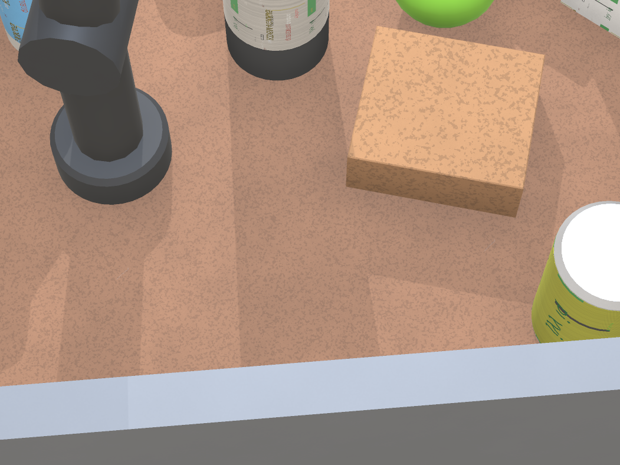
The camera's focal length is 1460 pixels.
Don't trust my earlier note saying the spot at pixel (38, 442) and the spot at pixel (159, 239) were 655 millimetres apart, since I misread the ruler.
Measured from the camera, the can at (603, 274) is 881 millimetres away.
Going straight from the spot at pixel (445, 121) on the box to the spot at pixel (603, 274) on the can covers 180 millimetres.
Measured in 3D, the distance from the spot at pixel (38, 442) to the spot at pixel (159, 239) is 497 millimetres.
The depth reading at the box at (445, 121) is 1004 millimetres.
